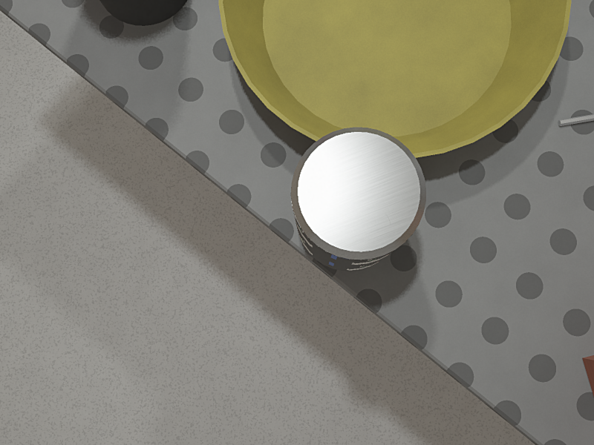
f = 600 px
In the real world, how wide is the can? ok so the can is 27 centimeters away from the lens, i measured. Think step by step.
Distance from the camera = 27.0 cm (your figure)
Endpoints: (297, 226), (419, 165)
Size in the image = √((419 - 297)² + (226 - 165)²) = 136 px
Actual size = distance from the camera · size in the image / focal length = 27.0 · 136 / 600 = 6.1 cm
